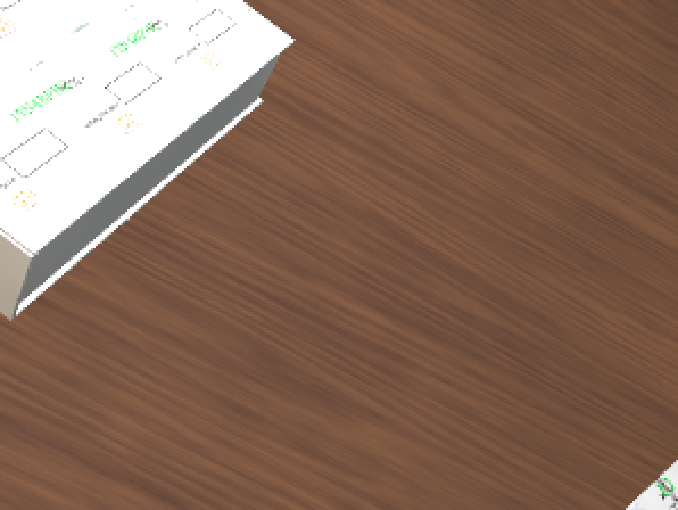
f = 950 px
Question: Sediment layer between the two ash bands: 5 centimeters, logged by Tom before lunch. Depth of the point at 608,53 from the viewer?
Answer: 56.8 centimeters

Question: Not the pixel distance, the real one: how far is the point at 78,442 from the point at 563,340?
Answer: 21 centimeters

